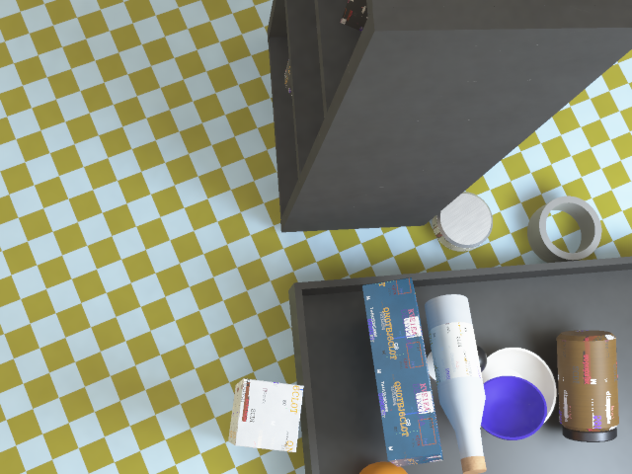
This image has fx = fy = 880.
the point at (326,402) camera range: 123.3 cm
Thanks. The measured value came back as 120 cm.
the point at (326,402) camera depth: 120 cm
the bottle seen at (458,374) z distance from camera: 110.5 cm
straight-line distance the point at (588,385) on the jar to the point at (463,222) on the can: 27.7 cm
